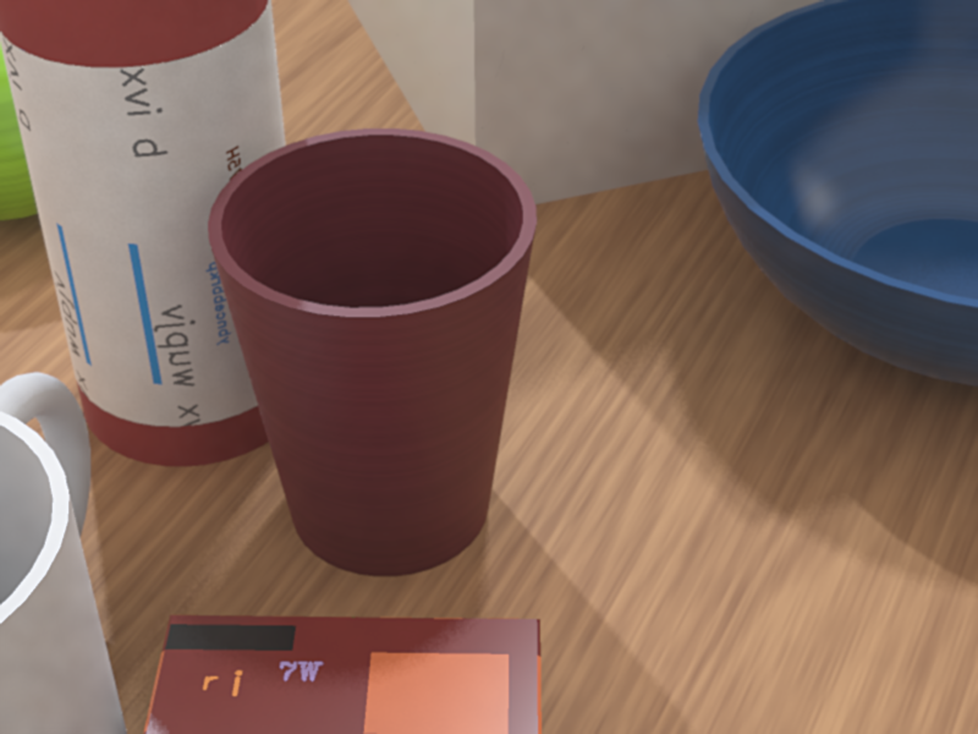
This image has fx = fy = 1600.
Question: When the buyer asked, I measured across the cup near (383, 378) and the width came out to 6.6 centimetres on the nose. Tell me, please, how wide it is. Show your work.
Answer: Real span: about 6.6 cm (given)
There's nothing to calculate: the width is 6.6 cm.
